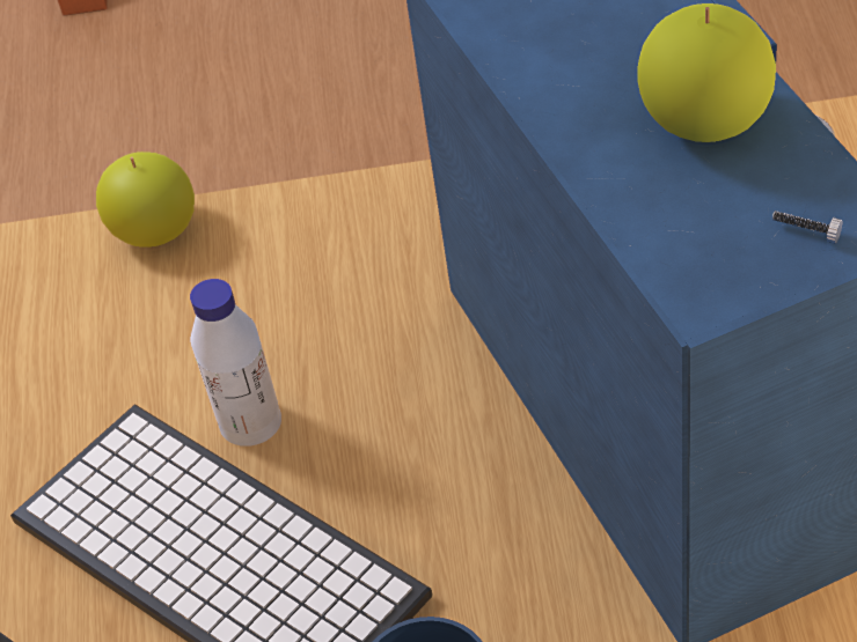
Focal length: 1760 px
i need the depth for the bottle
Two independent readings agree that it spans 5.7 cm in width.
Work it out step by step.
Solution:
True size ~ 5.7 cm (as stated)
Edges: (200, 372), (262, 351)
Apparent size = sqrt((262 - 200)**2 + (372 - 351)**2) = 65 px
Depth = focal length * true size / apparent size = 1760 * 5.7 / 65 = 154.3 cm
